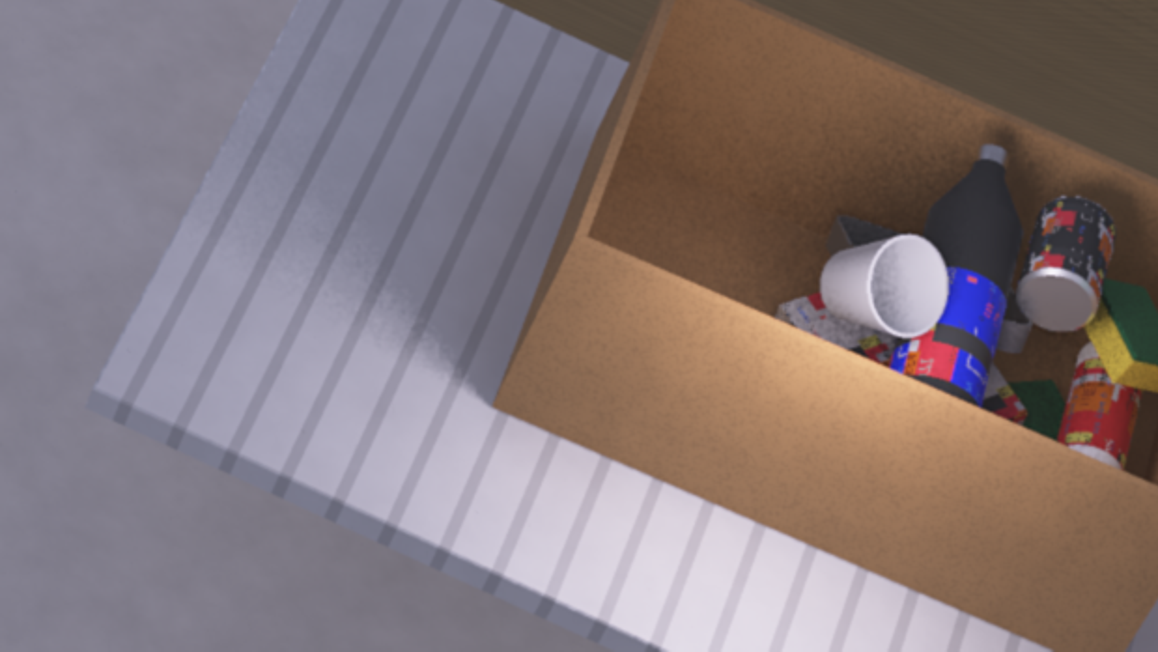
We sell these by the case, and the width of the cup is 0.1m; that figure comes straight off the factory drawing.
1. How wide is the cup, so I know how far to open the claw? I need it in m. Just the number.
0.1
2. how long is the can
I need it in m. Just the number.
0.1
